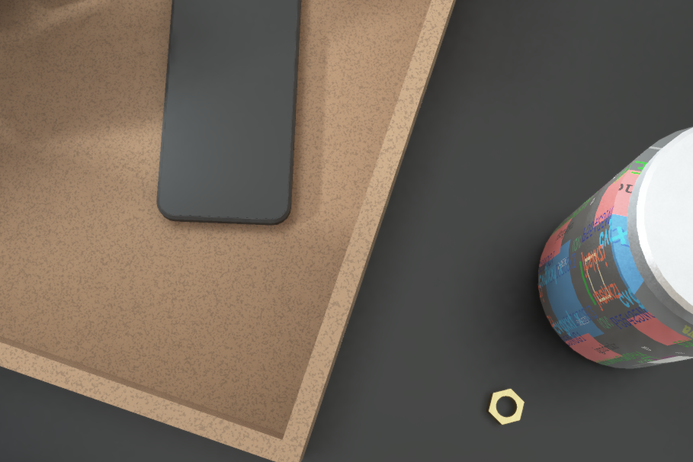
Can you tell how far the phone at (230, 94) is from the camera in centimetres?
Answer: around 48.6 cm
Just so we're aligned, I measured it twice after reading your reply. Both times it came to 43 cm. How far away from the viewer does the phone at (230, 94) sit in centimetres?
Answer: 43 cm
